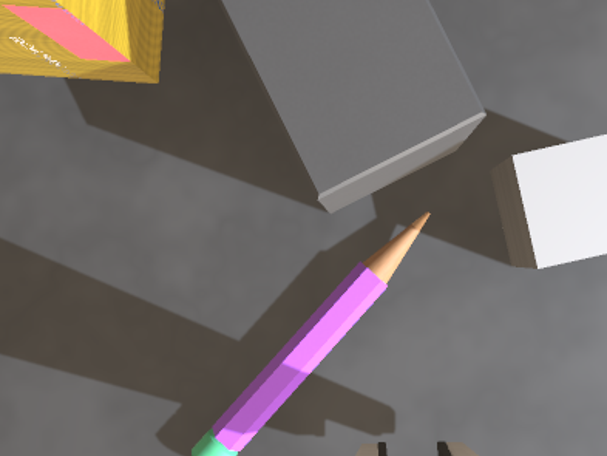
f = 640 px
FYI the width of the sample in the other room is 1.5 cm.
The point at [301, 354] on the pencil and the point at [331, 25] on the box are 8 cm apart.
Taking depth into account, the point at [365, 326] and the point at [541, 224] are 6 cm apart.
